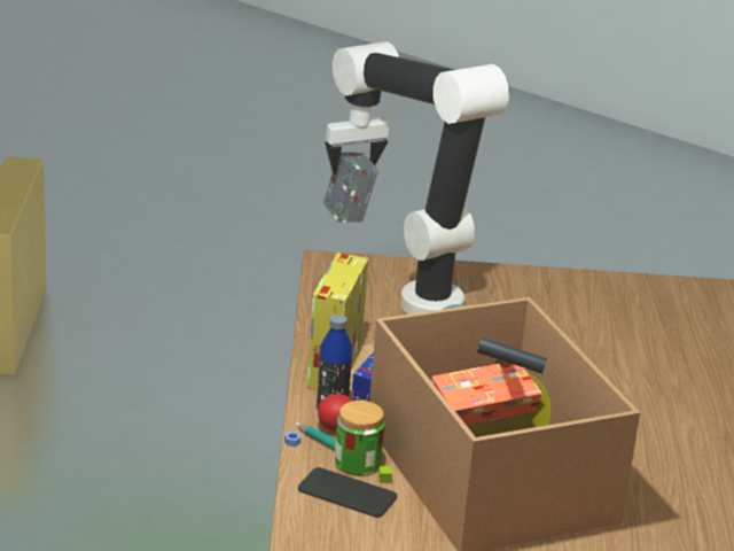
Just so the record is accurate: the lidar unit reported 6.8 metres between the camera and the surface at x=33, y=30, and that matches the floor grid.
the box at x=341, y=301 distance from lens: 3.2 metres.
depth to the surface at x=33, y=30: 6.8 metres.
